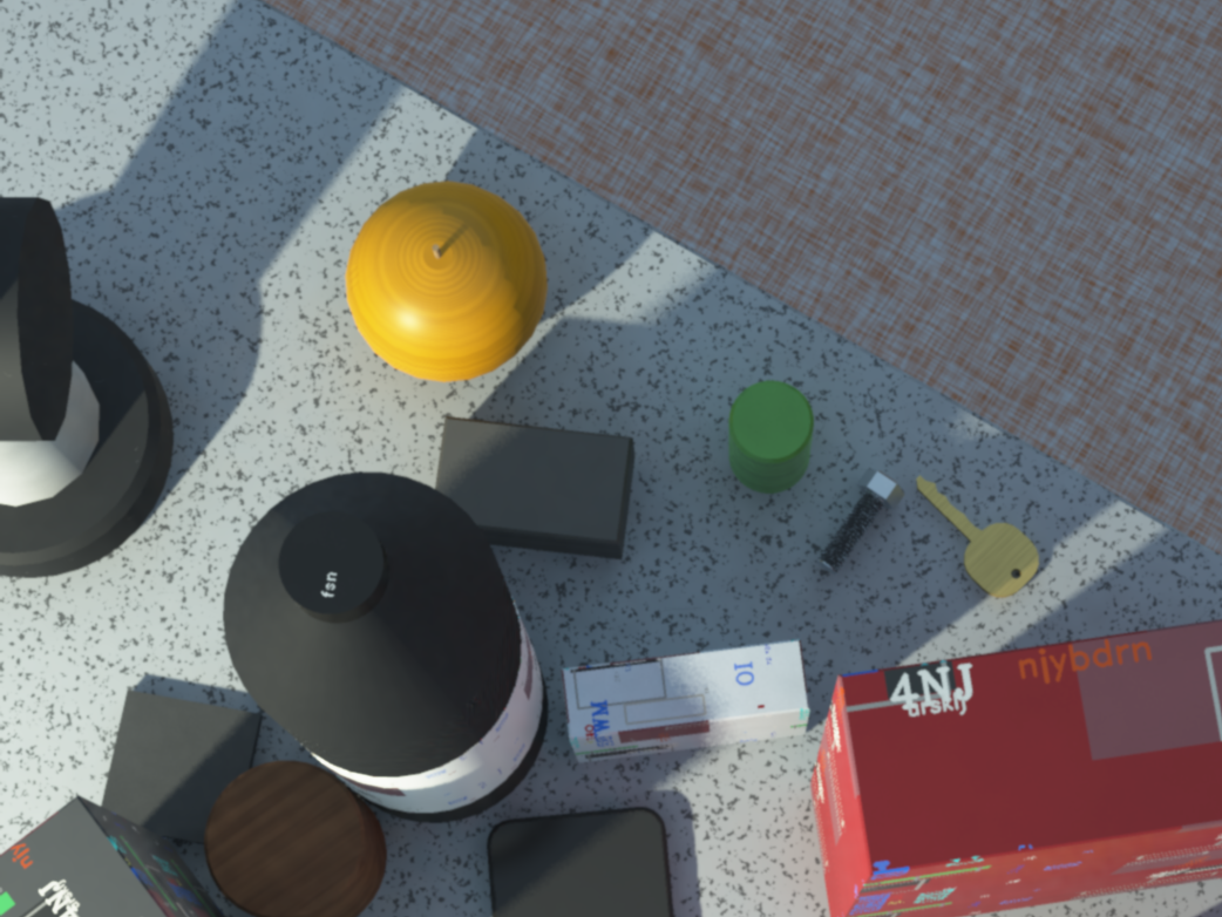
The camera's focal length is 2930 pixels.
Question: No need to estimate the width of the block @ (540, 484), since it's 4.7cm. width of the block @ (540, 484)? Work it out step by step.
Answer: Real span: about 4.7 cm, as given
There's nothing to calculate: the width is 4.7 cm.
